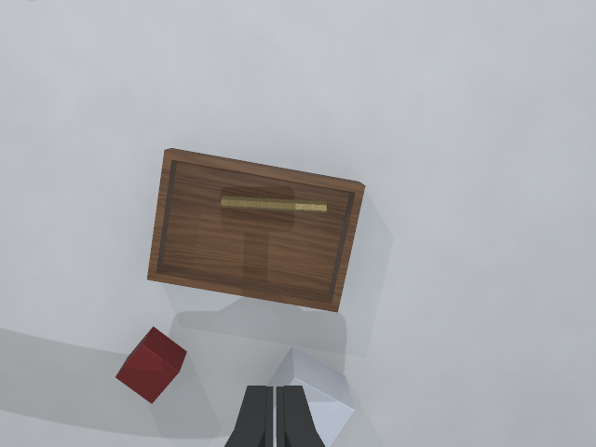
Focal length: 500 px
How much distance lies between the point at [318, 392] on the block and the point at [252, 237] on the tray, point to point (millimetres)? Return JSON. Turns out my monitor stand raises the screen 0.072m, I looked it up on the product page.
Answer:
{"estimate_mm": 107}
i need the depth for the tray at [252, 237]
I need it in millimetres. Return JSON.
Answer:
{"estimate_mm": 329}
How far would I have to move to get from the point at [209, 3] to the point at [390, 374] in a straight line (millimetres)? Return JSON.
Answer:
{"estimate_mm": 276}
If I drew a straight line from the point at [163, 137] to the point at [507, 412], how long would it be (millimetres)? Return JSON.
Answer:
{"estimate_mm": 308}
